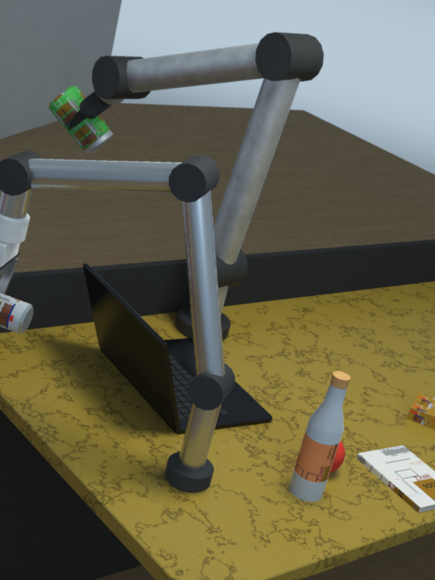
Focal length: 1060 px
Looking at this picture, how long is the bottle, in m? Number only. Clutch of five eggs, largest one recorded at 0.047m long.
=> 0.24
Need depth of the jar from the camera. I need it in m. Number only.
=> 2.48
